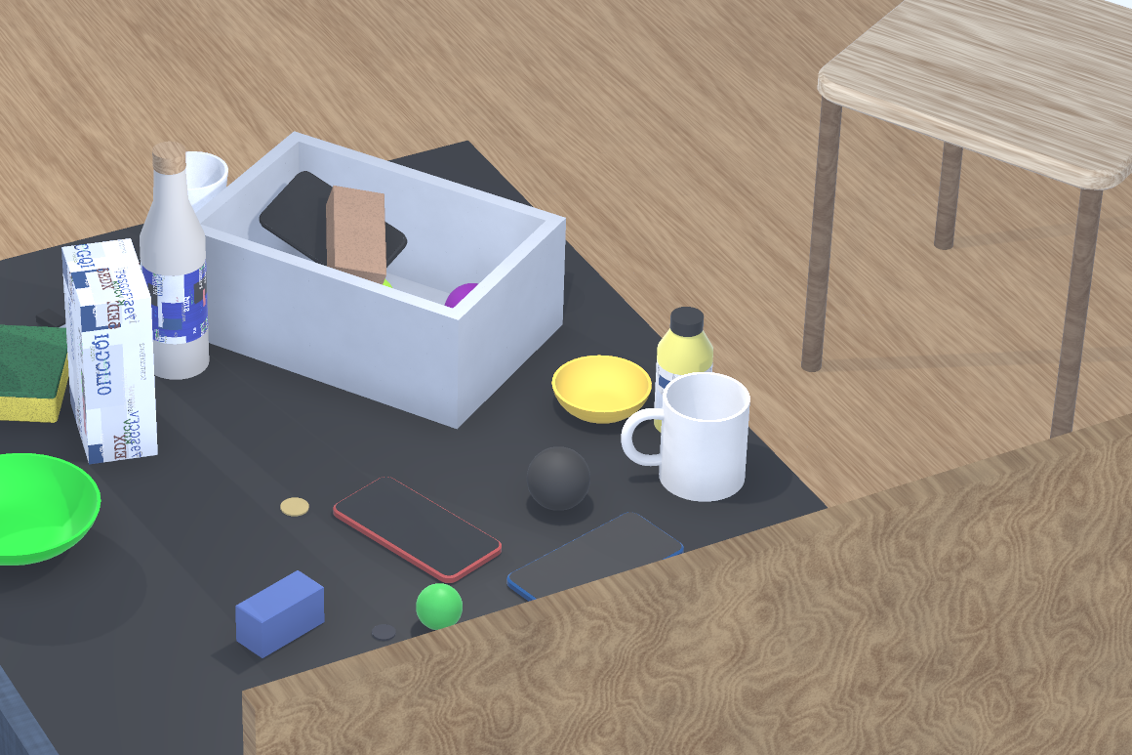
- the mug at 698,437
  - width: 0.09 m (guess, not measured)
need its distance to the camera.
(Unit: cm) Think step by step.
Actual size ≈ 11.1 cm
Endpoints: (622, 431), (747, 439)
Size in the image = √((747 - 622)² + (439 - 431)²) = 125 px
Focal length ≈ 3800 px
Depth = focal length · actual size / size in the image = 3800 · 11.1 / 125 = 337.4 cm
